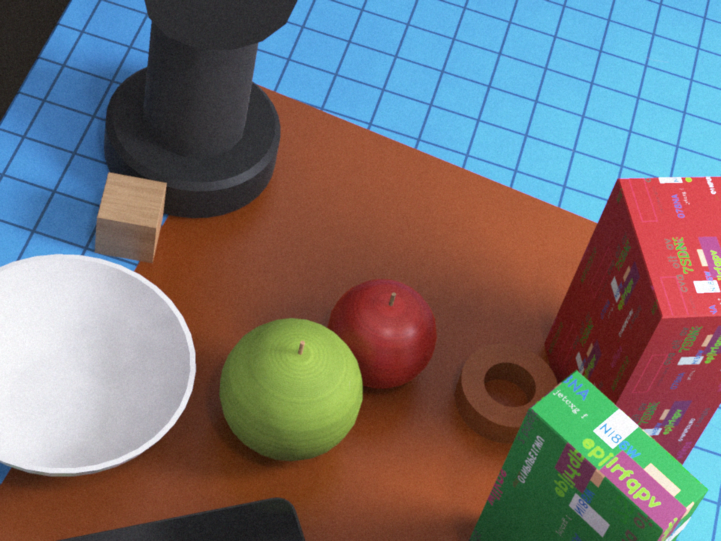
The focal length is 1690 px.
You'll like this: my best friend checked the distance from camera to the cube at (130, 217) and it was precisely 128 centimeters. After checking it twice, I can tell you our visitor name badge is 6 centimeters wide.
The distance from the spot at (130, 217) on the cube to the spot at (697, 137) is 52 centimeters.
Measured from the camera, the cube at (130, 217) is 128 centimeters away.
